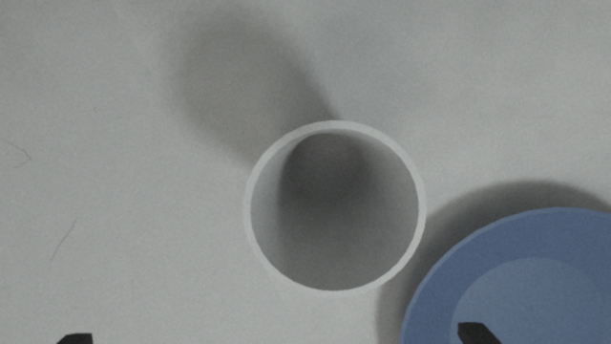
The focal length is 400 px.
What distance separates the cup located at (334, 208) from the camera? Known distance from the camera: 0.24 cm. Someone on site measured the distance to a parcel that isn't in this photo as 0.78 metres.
Roughly 0.24 metres. The 0.24 cm figure must have the wrong number or unit.
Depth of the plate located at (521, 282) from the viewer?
Approximately 0.26 metres.
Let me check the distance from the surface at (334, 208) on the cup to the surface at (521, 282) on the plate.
Straight line: 0.14 metres.
